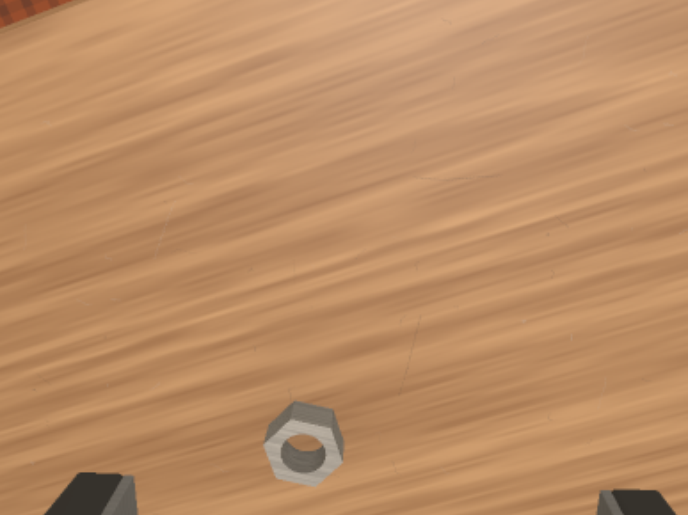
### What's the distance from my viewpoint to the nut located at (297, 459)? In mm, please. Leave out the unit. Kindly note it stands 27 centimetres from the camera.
270

